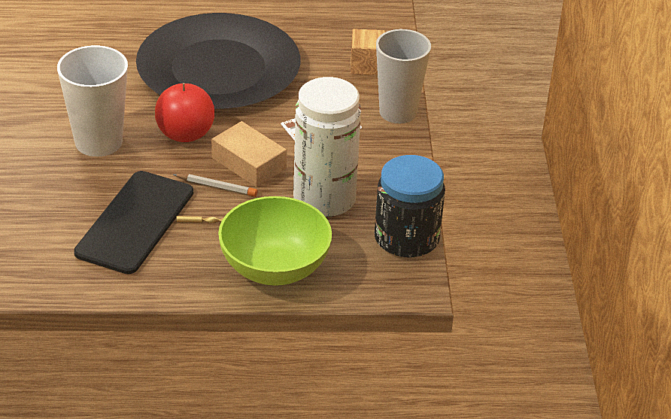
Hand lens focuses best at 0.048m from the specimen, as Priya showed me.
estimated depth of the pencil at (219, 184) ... 1.8m
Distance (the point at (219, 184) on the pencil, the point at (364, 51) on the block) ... 0.29m
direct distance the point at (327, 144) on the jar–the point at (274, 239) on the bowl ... 0.13m
